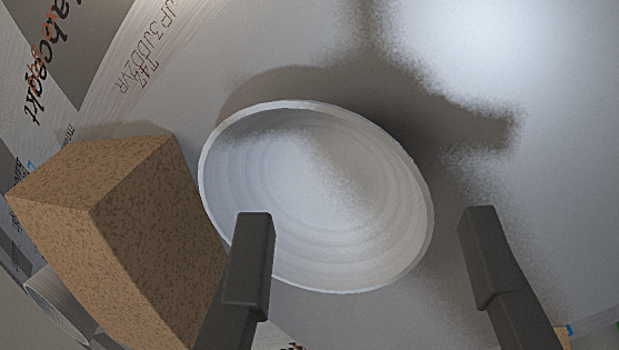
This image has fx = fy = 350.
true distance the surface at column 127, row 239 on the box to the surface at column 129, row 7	12.6 cm
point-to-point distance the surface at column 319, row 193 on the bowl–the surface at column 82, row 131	19.5 cm
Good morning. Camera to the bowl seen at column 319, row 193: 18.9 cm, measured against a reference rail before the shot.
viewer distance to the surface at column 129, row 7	16.3 cm
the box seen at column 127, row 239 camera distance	16.5 cm
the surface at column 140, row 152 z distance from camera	18.7 cm
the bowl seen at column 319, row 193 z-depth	18.9 cm
